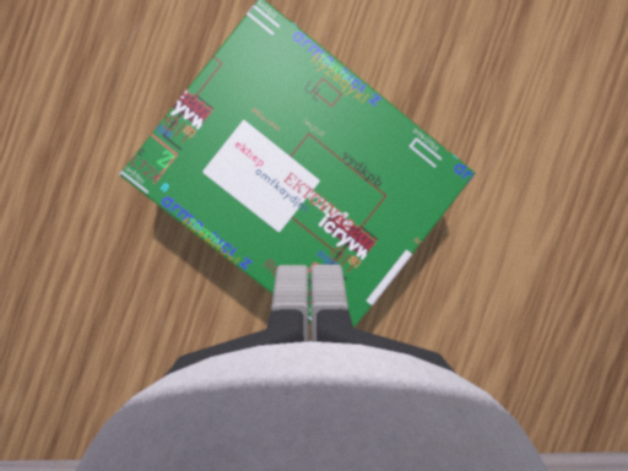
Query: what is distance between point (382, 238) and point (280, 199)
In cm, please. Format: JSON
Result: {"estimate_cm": 3.9}
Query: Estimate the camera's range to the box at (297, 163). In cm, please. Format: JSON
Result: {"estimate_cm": 15.2}
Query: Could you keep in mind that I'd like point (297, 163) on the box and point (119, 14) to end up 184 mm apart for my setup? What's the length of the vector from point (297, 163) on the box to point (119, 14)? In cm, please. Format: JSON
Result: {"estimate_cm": 11.7}
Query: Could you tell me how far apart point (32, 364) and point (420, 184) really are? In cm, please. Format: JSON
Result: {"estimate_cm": 18.7}
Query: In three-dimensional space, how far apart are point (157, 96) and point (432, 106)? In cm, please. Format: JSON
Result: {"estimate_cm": 12.6}
